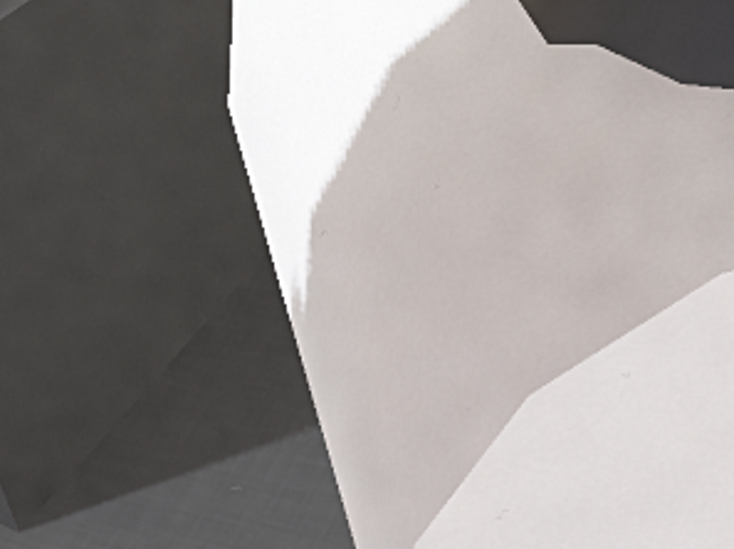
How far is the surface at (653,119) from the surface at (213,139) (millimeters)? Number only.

321

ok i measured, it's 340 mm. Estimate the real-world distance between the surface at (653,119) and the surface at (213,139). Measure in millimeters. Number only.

340

